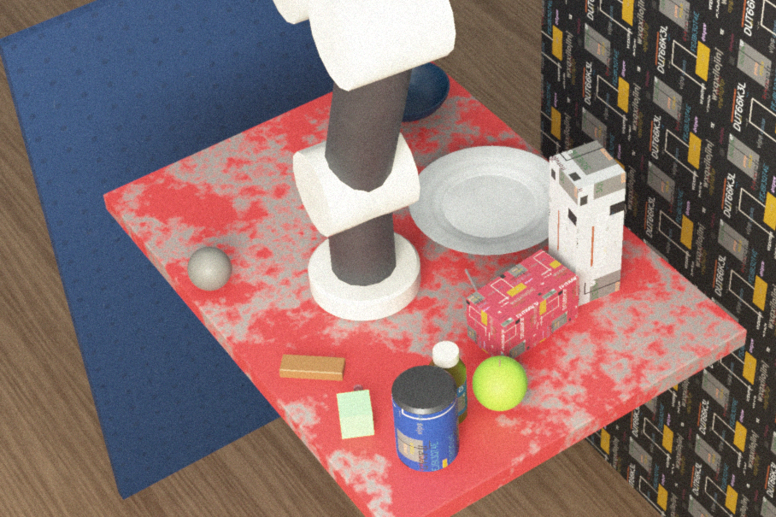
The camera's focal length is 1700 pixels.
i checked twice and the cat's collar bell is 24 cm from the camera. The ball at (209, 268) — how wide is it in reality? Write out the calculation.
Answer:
Depth: about 216.2 cm
Opposite edges: (187, 268), (231, 268)
Size in pixels = 231 - 187 = 44 px
True size = depth * size in pixels / focal length = 216.2 * 44 / 1700 = 5.6 cm
